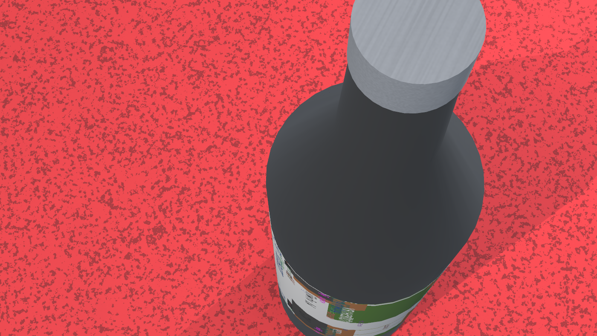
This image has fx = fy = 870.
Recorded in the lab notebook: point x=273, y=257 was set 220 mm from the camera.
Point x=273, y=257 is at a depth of 220 mm.
